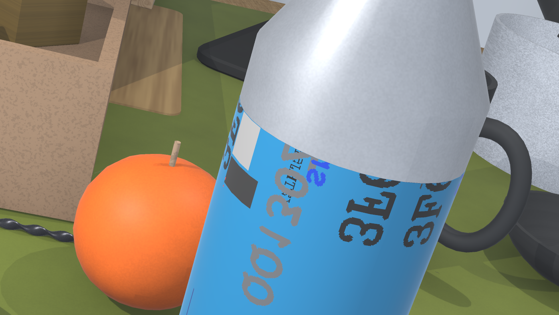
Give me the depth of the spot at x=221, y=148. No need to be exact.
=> 52 cm.
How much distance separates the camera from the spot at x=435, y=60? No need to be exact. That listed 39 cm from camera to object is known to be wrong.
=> It's about 22 cm away.
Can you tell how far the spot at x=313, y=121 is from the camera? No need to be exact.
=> It's roughly 22 cm from the lens.
